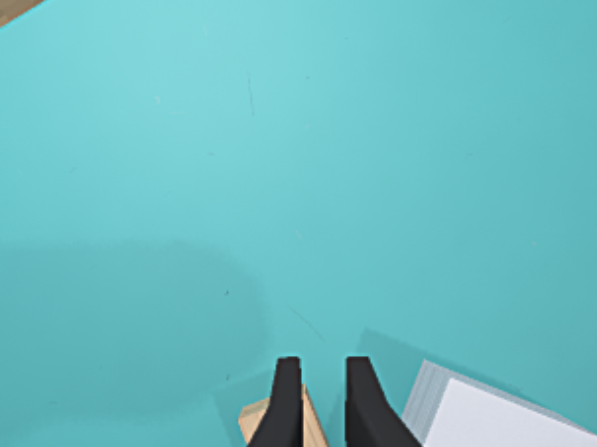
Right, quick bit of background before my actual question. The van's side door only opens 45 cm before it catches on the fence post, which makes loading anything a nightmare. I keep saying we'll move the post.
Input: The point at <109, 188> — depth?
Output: 30.8 cm
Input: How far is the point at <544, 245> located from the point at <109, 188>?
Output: 17.6 cm
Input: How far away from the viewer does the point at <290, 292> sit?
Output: 30.5 cm
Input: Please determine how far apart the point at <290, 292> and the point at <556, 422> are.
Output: 10.9 cm
